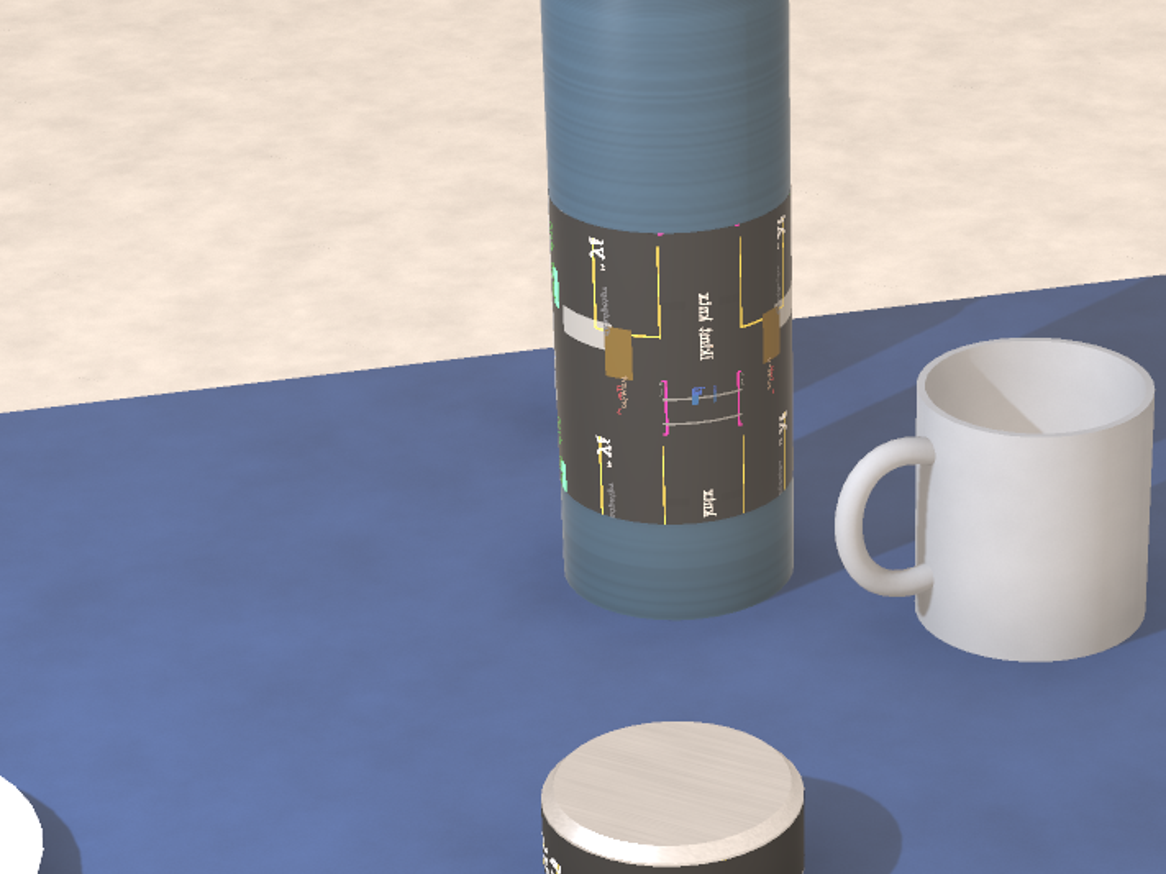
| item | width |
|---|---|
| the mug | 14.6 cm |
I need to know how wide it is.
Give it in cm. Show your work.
True span ≈ 14.6 cm, as given
There's nothing to calculate: the width is 14.6 cm.
